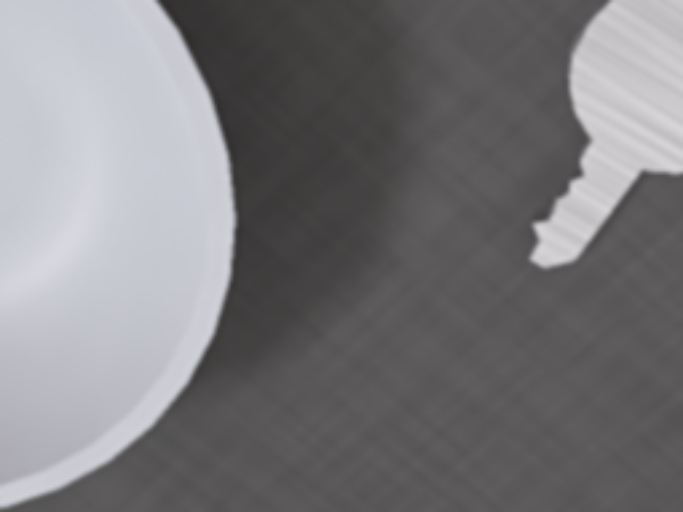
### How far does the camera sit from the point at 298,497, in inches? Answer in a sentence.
The depth is 8.9 in.

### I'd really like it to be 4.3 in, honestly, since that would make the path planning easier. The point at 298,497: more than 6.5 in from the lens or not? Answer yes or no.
Yes.

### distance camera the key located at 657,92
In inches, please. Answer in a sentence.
The camera is 7.5 in from the key located at 657,92.

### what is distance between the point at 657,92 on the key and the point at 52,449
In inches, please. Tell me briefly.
Straight line: 3.5 in.

